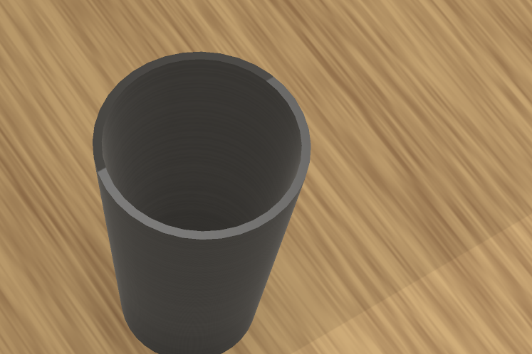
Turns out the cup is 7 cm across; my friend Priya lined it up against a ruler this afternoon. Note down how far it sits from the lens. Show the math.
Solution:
Actual size = 7.0 cm, as given
Edge pixels: (95, 168), (282, 237)
Size in pixels = √((282 - 95)² + (237 - 168)²) = 199 px
Focal length ≈ 2270 px
Depth = focal length · actual size / size in pixels = 2270 · 7.0 / 199 = 79.8 cm
